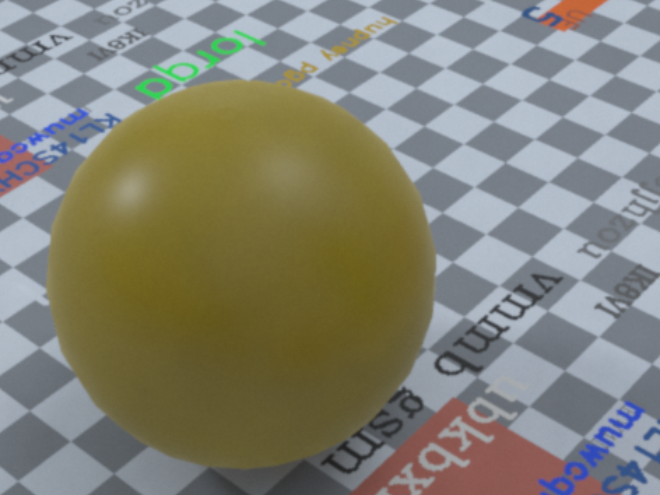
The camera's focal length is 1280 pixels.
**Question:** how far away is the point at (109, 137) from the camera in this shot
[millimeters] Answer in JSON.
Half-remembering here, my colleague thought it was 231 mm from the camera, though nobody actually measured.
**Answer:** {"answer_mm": 229}

